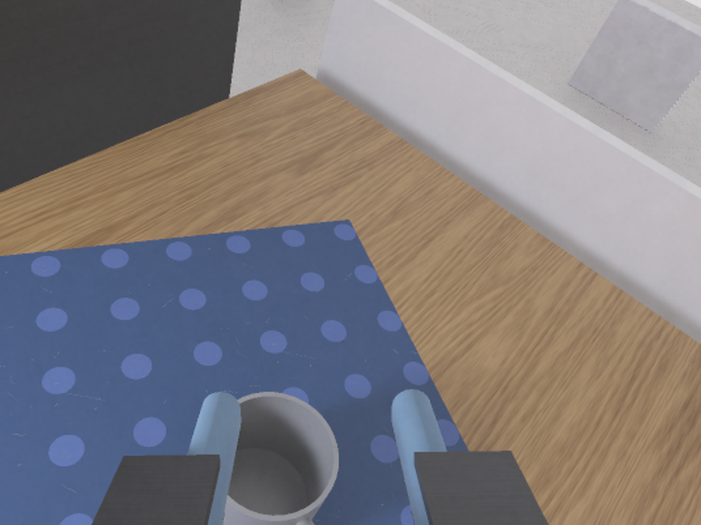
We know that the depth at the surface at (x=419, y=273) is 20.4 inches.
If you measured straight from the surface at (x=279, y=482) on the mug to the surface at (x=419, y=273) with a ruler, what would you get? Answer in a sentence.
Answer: It comes to 8.9 inches.
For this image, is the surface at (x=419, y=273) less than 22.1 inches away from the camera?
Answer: yes
